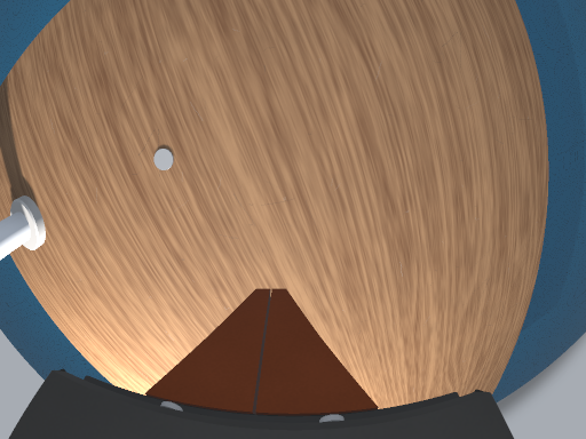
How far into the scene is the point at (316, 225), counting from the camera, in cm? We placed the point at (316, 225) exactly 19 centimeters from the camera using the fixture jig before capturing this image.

19 centimetres.

